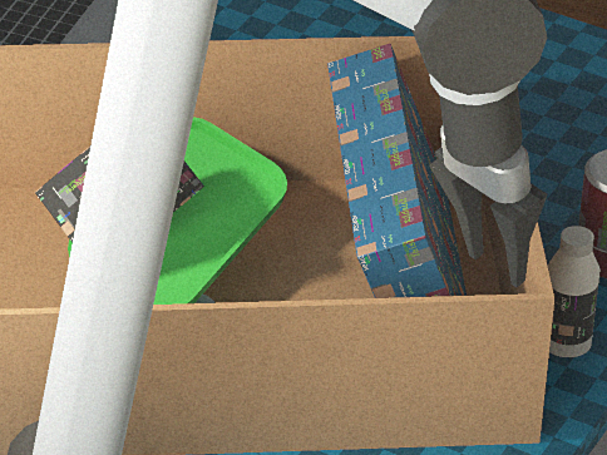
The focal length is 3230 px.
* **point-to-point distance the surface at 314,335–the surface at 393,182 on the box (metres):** 0.18
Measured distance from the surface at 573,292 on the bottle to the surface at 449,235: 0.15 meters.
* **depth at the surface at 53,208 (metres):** 2.82
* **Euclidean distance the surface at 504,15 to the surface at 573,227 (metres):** 0.61
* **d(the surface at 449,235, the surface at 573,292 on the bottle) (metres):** 0.15
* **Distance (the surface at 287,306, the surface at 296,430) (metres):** 0.14
